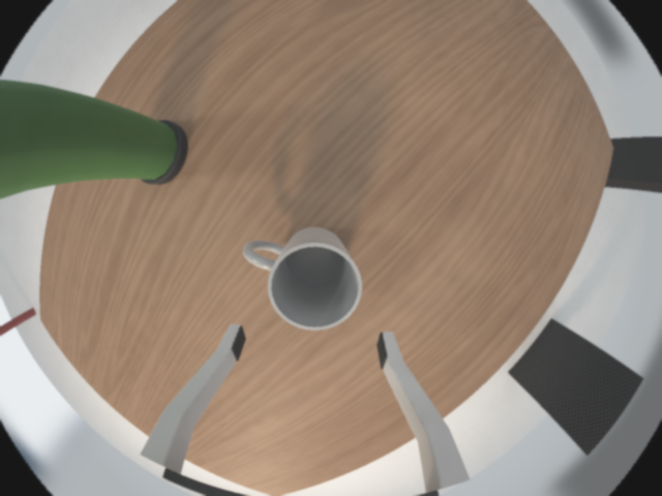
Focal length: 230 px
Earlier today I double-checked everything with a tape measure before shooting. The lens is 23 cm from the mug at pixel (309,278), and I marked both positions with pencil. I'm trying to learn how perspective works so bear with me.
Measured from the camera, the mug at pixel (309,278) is 23 cm away.
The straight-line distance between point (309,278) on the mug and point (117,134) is 21 cm.
